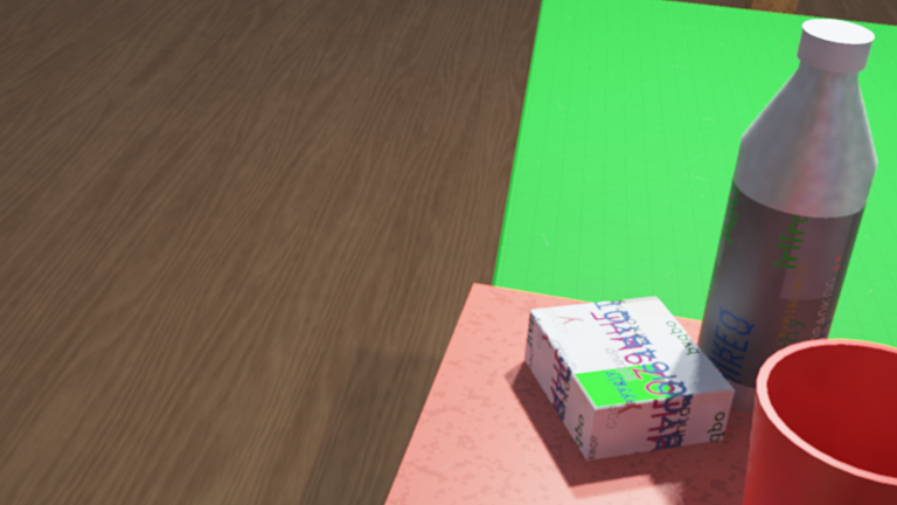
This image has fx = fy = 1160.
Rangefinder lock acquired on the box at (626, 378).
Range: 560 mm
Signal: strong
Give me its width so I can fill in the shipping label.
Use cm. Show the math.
Distance ~ 56.0 cm (given)
Opposite edges: (542, 388), (710, 362)
Size in pixels = sqrt((710 - 542)**2 + (388 - 362)**2) = 170 px
True size = distance * size in pixels / focal length = 56.0 * 170 / 1160 = 8.2 cm
